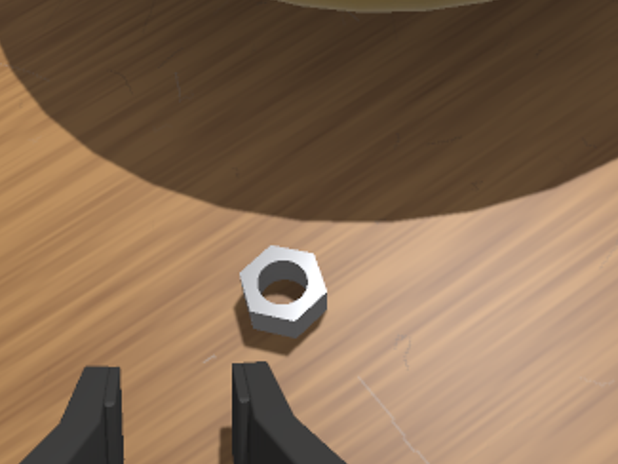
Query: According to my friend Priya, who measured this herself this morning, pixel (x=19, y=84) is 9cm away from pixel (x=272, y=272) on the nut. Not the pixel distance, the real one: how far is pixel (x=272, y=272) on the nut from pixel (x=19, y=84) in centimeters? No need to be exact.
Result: 9cm.
